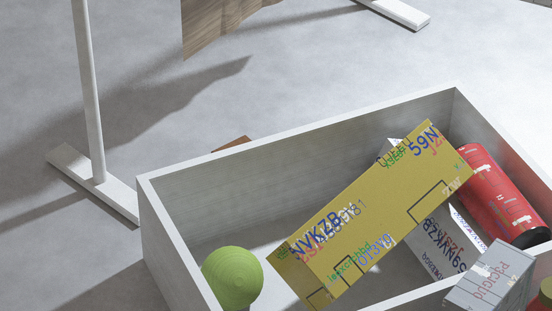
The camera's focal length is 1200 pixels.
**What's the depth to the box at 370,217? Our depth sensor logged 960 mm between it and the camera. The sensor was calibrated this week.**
960 mm

